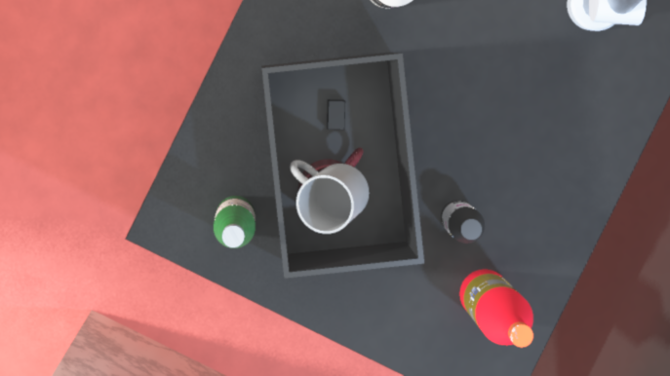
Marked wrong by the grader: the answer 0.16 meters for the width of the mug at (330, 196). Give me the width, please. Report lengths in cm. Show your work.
Depth: about 198.6 cm
Edge pixels: (297, 196), (368, 196)
Apparent size = 368 - 297 = 71 px
Focal length: about 1390 px
Physical size = depth * apparent size / focal length = 198.6 * 71 / 1390 = 10.1 cm
